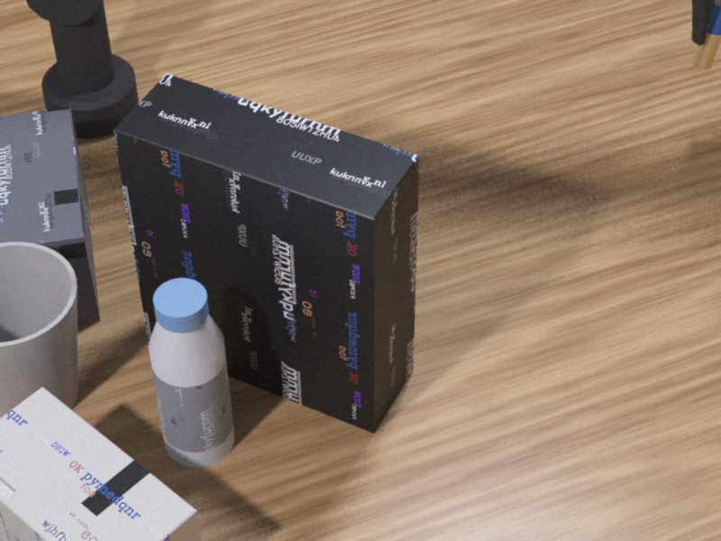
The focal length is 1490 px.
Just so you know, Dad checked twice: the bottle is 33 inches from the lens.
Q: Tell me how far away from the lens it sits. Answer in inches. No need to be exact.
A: 33
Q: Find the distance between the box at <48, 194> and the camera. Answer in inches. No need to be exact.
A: 37
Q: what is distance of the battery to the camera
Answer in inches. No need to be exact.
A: 41
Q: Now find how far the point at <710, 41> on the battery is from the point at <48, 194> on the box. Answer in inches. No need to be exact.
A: 18
